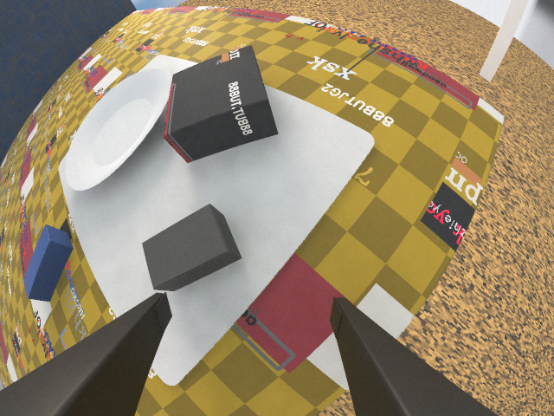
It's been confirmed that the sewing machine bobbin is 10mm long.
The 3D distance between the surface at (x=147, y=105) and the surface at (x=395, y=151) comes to 250mm.
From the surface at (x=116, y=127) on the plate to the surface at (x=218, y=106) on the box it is 169mm.
